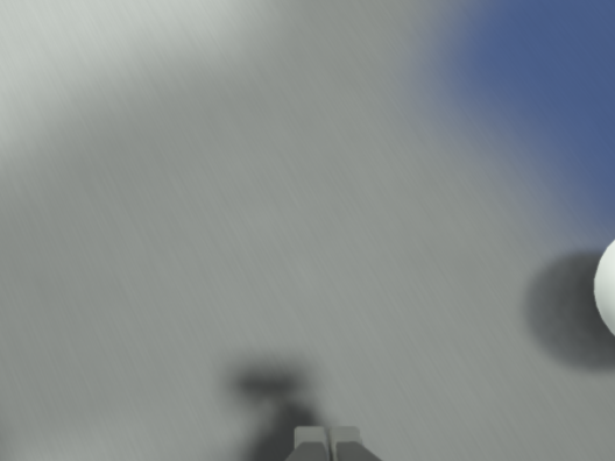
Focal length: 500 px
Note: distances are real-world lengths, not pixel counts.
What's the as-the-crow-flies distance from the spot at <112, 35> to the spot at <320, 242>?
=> 13.8 centimetres.
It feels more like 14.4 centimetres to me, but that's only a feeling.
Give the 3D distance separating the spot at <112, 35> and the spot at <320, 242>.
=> 13.8 centimetres.
